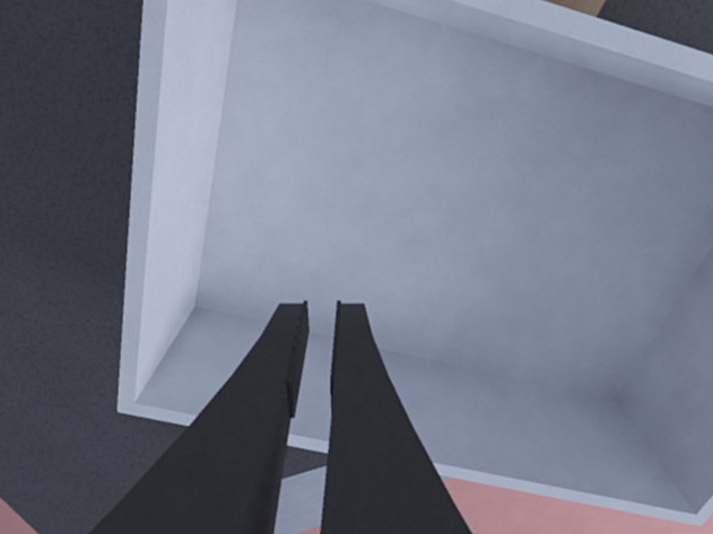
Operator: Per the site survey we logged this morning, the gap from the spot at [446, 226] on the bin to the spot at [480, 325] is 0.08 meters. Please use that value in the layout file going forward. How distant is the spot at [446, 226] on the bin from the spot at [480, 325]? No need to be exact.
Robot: 0.08 meters
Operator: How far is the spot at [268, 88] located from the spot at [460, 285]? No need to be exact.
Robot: Approx. 0.17 meters
